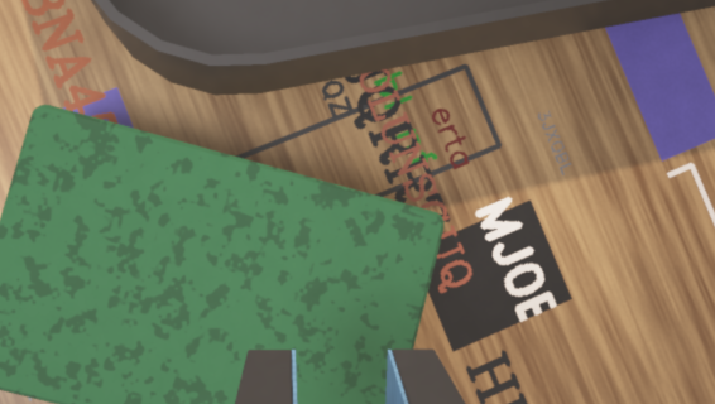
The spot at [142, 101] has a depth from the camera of 0.19 m.
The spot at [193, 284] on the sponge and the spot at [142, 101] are 0.06 m apart.
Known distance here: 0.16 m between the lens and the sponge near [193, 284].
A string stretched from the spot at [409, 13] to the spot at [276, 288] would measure 0.09 m.
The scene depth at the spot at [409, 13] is 0.2 m.
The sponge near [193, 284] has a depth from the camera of 0.16 m.
